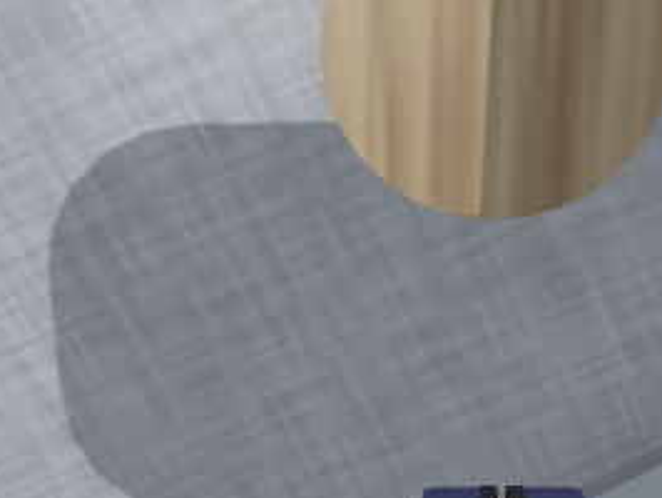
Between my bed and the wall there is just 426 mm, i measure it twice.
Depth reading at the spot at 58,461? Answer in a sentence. The camera is separated from the spot at 58,461 by 202 mm.
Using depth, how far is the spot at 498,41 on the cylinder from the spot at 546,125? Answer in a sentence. The spot at 498,41 on the cylinder and the spot at 546,125 are 12 mm apart.
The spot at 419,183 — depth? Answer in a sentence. The distance from the camera to the spot at 419,183 is 125 mm.
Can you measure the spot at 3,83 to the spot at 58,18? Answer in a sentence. Measured in 3D, the distance from the spot at 3,83 to the spot at 58,18 is 15 mm.
